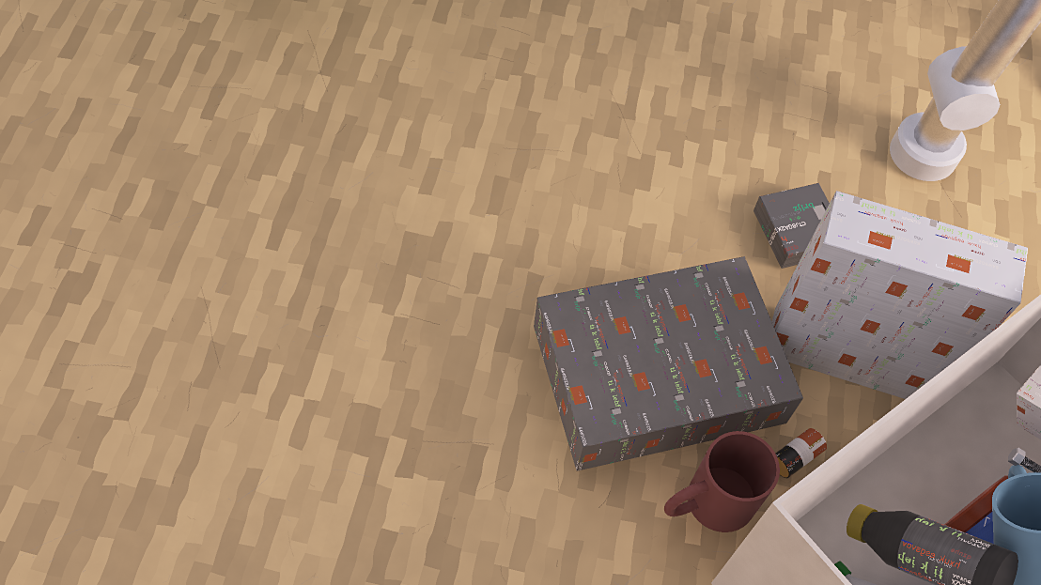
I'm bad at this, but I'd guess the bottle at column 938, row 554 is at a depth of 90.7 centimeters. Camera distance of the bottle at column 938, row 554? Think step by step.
Actual span ≈ 4.6 cm
Endpoints: (919, 578), (942, 524)
Apparent span = √((942 − 919)² + (578 − 524)²) = 59 px
Focal length ≈ 1070 px
Distance from the camera = focal length × actual span / apparent span = 1070 × 4.6 / 59 = 83.4 cm
